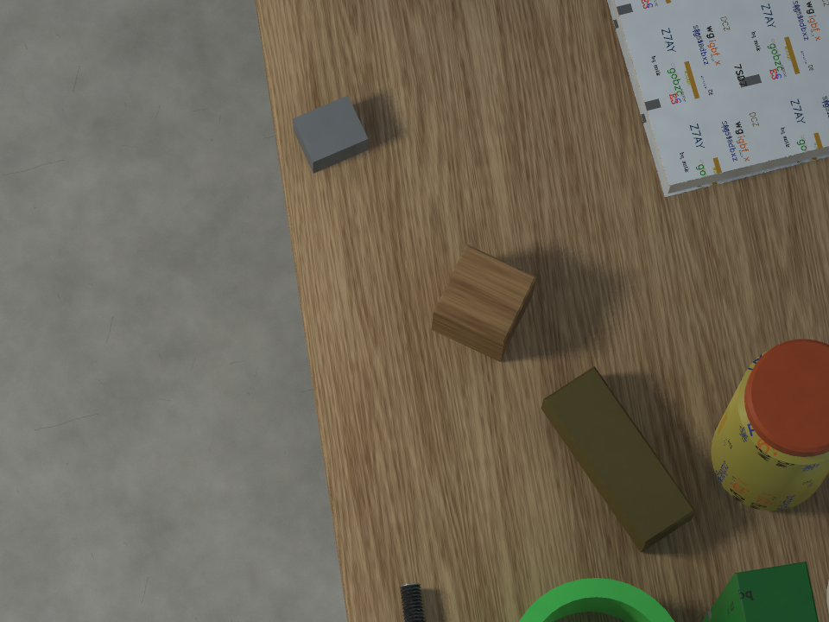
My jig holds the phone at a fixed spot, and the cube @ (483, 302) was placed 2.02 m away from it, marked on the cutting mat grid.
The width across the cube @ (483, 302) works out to 0.05 m.
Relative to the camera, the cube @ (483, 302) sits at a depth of 2.02 m.
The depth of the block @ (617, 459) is 2.01 m.
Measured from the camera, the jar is 1.87 m away.
